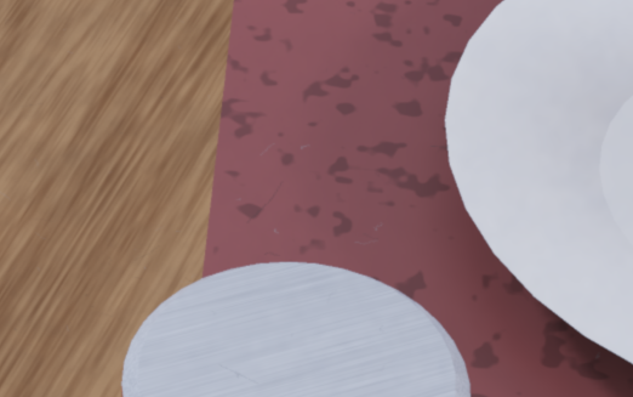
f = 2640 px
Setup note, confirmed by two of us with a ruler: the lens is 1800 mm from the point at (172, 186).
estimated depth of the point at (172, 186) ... 1800 mm.
